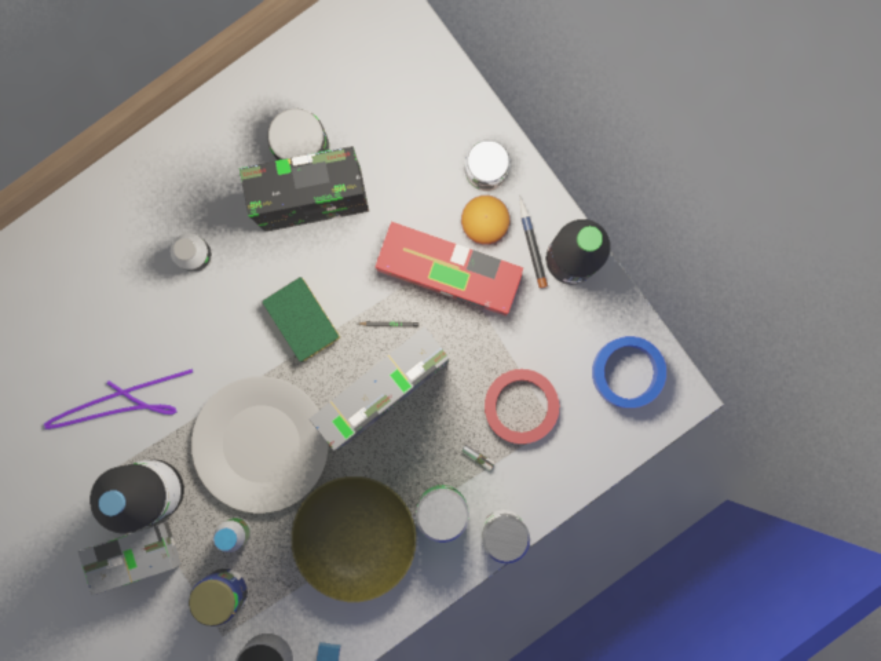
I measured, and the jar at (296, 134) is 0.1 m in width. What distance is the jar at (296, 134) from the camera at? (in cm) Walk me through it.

True size ≈ 10.0 cm (given)
Edge pixels: (267, 137), (322, 127)
Size in the image = sqrt((322 - 267)^2 + (137 - 127)^2) = 56 px
Focal length ≈ 1640 px
Distance = focal length * true size / size in the image = 1640 * 10.0 / 56 = 292.9 cm
